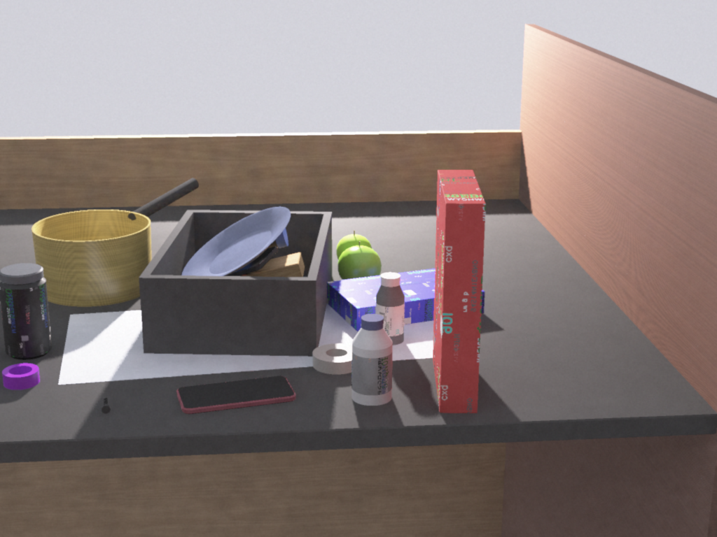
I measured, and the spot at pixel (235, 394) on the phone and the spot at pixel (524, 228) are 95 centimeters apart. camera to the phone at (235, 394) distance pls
142 centimeters
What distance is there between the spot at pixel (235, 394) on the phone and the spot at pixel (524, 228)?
95 centimeters
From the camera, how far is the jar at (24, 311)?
152 centimeters
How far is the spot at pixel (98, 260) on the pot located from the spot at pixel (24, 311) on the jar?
23 centimeters
